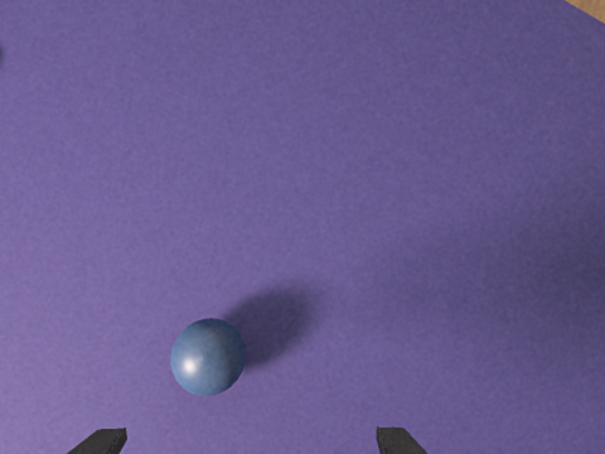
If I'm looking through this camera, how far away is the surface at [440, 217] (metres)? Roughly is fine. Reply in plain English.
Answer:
Measured from the camera, the surface at [440, 217] is 0.23 meters away.
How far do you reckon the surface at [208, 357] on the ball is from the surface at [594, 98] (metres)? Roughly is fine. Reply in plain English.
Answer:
As the crow flies, the surface at [208, 357] on the ball to the surface at [594, 98] is 0.31 meters.
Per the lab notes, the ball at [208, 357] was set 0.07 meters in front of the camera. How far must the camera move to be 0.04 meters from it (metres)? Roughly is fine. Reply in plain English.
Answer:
Going by the figure you gave, it's 0.03 meters.
